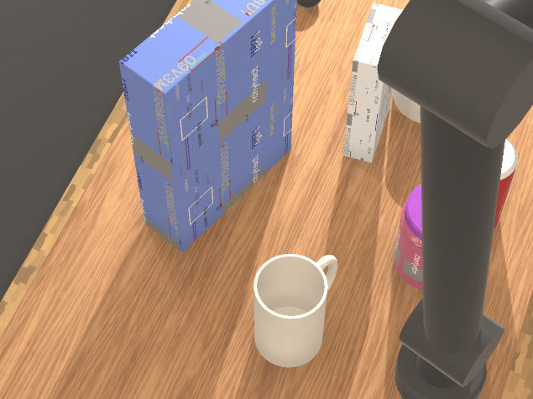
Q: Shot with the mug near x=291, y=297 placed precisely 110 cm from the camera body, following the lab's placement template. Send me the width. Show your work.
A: Distance from the camera ≈ 110.0 cm (from the question)
Edge pixels: (254, 309), (325, 311)
Span in pixels = √((325 − 254)² + (311 − 309)²) = 71 px
Focal length ≈ 1170 px
Physical span = distance from the camera × span in pixels ÷ focal length = 110.0 × 71 ÷ 1170 = 6.7 cm
